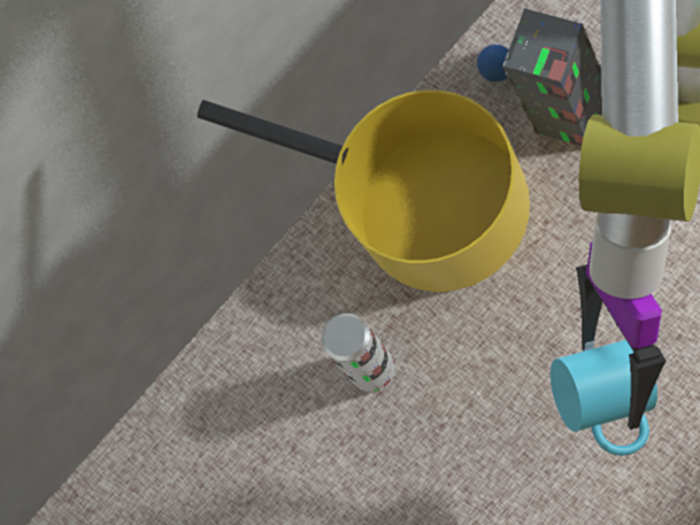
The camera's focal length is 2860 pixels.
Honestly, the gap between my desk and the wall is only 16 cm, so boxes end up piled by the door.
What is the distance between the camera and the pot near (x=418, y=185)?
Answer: 323 cm
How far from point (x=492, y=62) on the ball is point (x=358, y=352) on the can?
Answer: 39 cm
